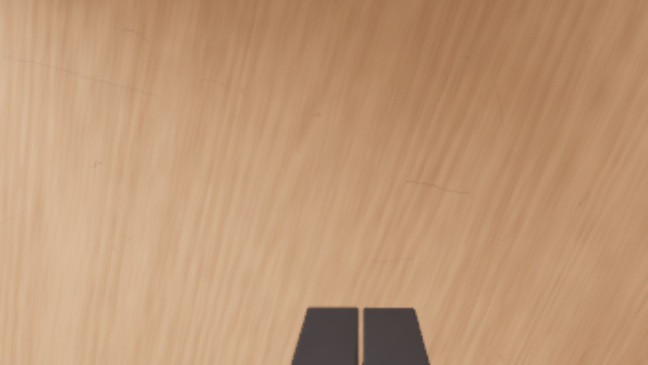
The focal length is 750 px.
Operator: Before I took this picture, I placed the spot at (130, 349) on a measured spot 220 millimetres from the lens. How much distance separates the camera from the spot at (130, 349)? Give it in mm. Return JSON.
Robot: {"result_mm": 220}
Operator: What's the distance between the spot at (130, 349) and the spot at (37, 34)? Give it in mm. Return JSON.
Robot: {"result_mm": 94}
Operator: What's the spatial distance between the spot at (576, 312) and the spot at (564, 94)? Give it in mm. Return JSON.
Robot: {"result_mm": 66}
